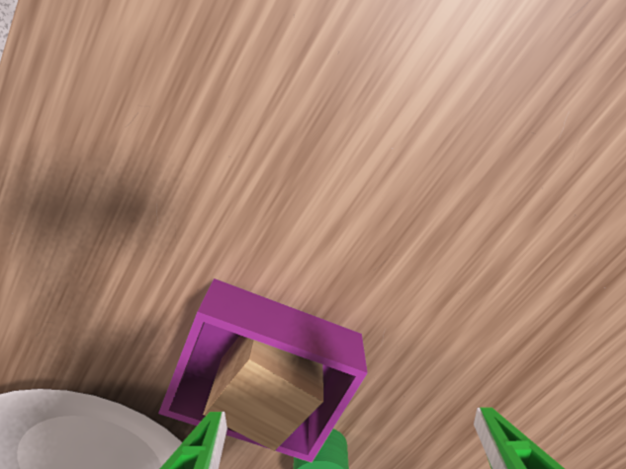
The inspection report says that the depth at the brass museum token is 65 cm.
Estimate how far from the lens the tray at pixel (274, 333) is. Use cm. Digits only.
24
